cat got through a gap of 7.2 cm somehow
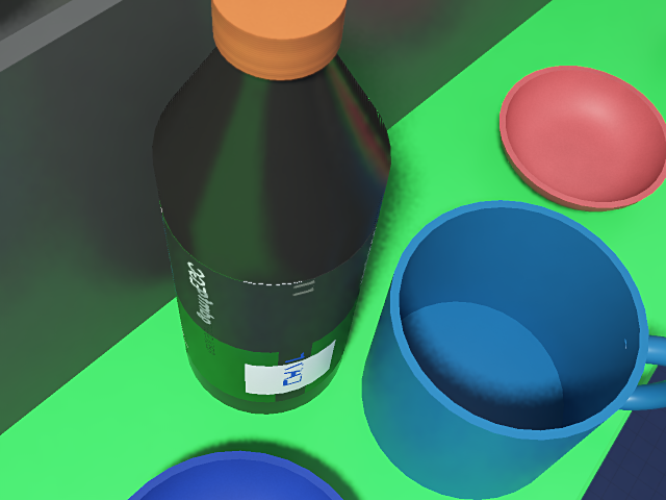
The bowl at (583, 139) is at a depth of 41.3 cm.
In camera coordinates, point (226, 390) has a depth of 31.9 cm.
